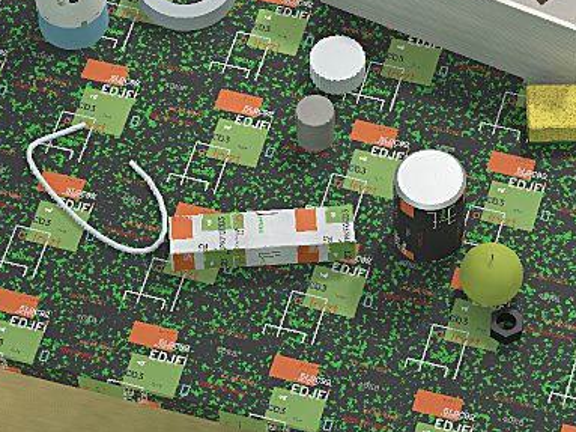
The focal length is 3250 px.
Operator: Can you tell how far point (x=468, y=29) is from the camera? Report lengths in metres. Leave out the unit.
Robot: 3.46
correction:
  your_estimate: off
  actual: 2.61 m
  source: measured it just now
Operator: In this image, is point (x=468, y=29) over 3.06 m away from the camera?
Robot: no
